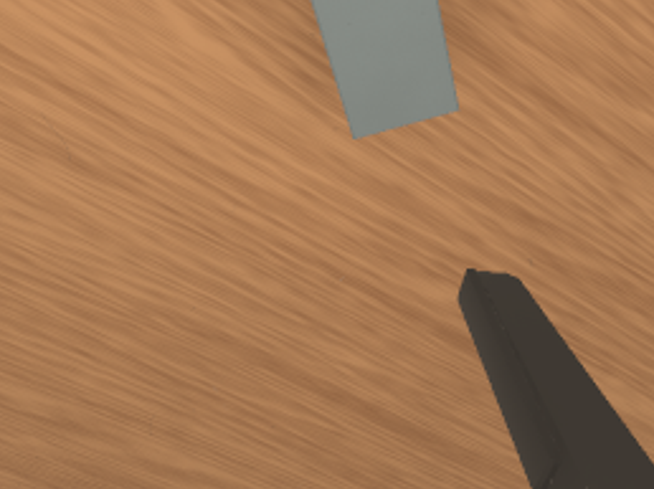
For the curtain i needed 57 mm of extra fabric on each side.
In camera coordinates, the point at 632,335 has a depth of 290 mm.
